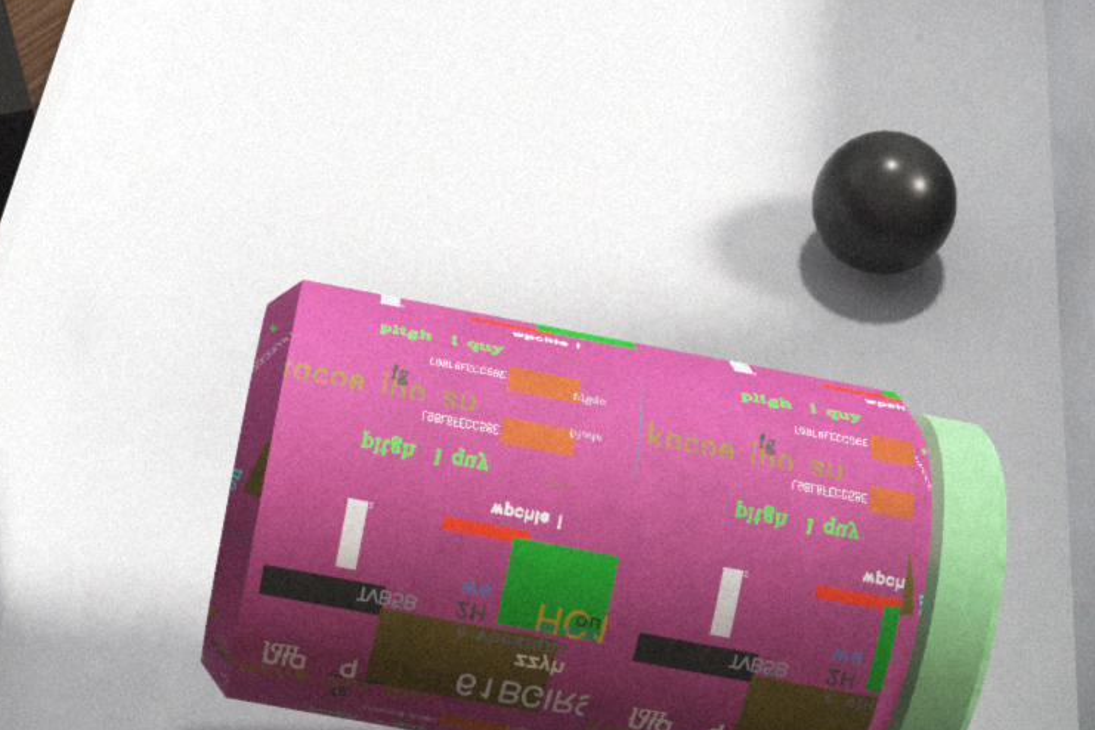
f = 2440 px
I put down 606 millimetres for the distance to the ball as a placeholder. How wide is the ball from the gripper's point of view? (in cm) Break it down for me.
Depth ≈ 62.7 cm
Opposite edges: (833, 254), (935, 151)
Span in pixels = sqrt((935 - 833)^2 + (254 - 151)^2) = 145 px
True span = depth * span in pixels / focal length = 62.7 * 145 / 2440 = 3.7 cm
